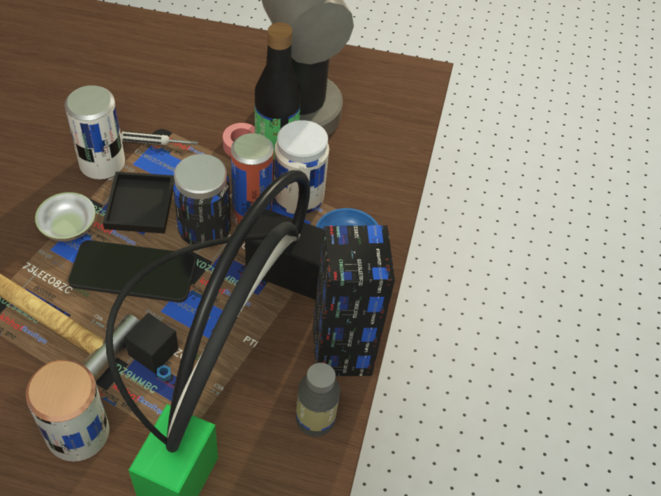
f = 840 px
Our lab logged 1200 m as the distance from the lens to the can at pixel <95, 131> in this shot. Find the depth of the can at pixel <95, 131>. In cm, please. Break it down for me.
1200 m can't be right, so I'll go by the picture.
Real span ~ 13.0 cm
Edge pixels: (85, 86), (107, 177)
Span in the image = sqrt((107 - 85)**2 + (177 - 86)**2) = 94 px
Depth = focal length * real span / span in the image = 840 * 13.0 / 94 = 116.2 cm
